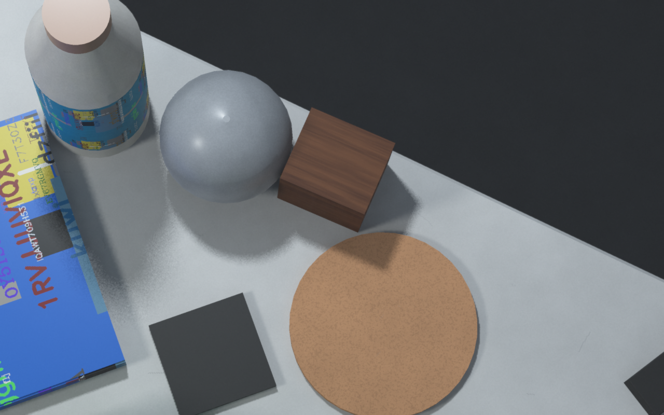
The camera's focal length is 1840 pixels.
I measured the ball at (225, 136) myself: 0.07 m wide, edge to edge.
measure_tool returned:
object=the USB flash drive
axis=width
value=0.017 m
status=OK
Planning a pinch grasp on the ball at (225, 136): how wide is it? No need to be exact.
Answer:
0.07 m
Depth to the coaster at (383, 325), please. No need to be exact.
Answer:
The camera is 1.01 m from the coaster at (383, 325).
